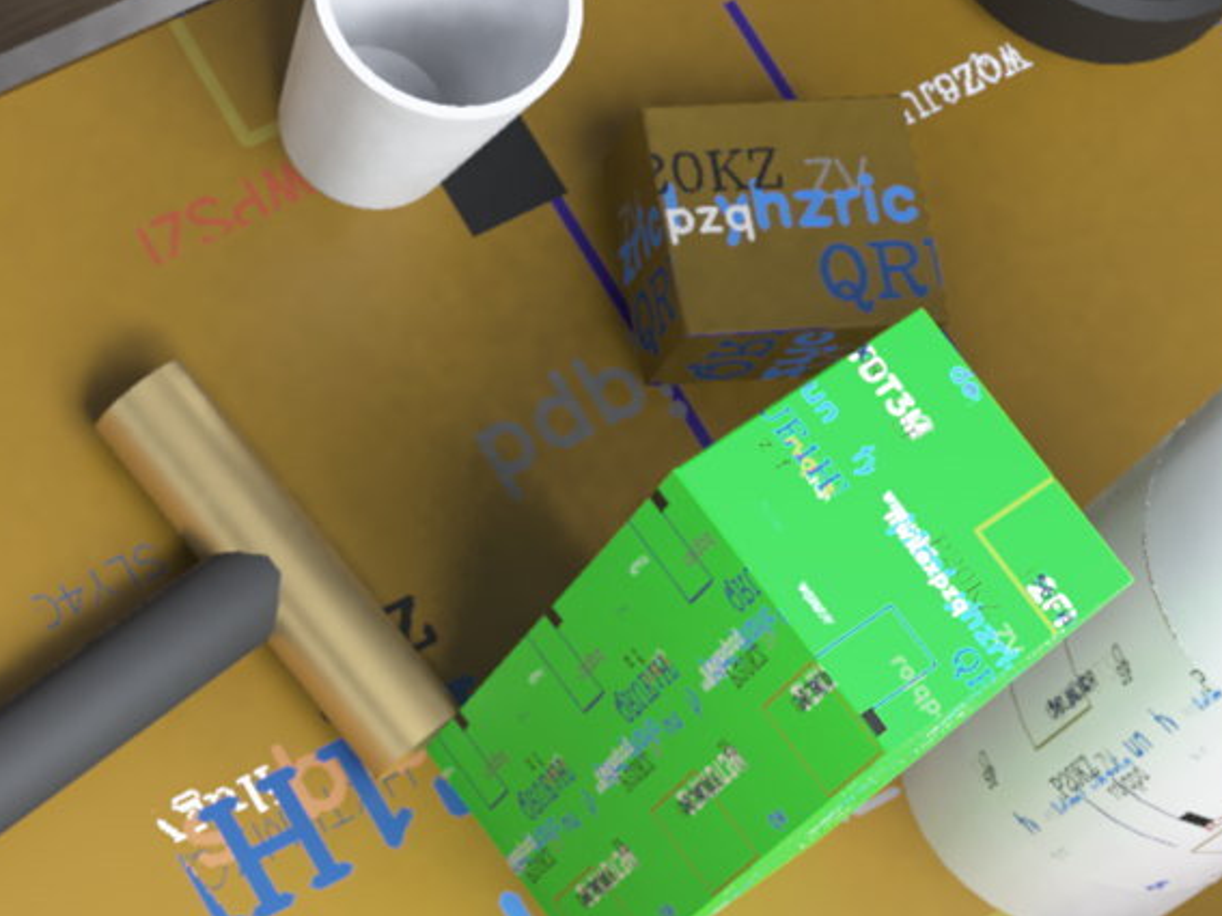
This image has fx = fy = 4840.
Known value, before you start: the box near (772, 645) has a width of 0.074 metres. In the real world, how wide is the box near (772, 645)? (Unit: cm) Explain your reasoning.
Actual size ≈ 7.4 cm (your figure)
Answer: 7.4 cm
